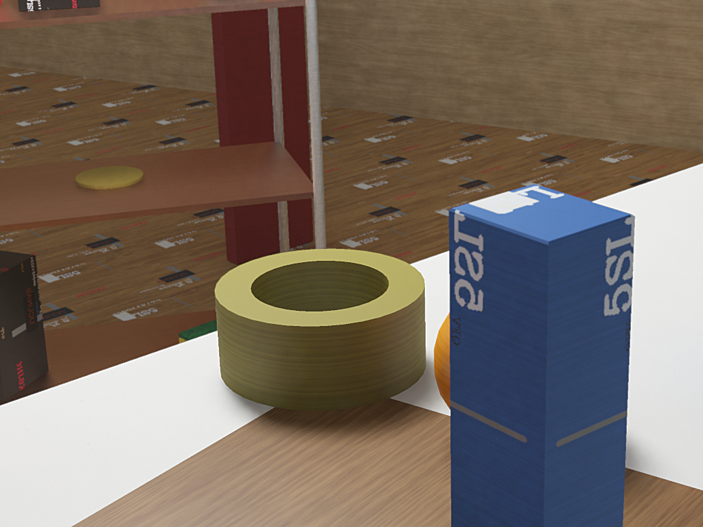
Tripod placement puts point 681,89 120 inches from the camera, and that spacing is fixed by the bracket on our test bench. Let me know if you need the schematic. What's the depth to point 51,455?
roughly 24.6 inches
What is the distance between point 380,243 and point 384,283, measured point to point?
roughly 74.7 inches
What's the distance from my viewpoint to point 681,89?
120 inches
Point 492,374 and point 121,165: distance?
roughly 50.4 inches
